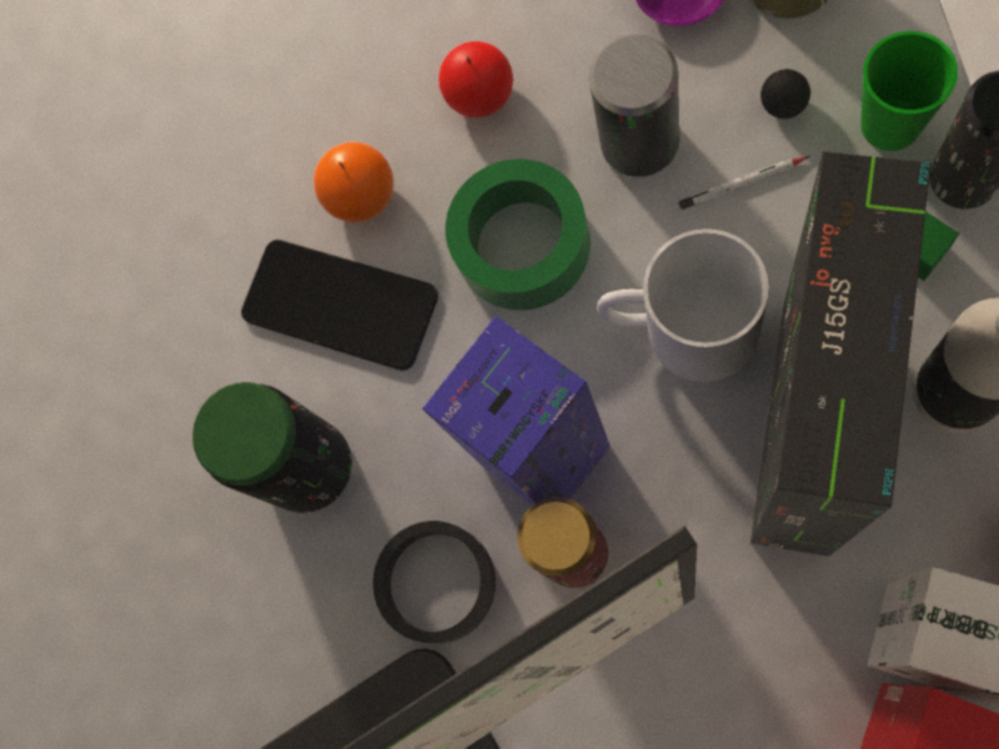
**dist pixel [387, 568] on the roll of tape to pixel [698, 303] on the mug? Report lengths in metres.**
0.323 metres

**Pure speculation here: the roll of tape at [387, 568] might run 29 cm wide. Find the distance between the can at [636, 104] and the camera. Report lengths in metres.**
0.86 metres

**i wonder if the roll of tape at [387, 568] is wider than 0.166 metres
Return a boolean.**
False

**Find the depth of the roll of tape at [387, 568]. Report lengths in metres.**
0.913 metres

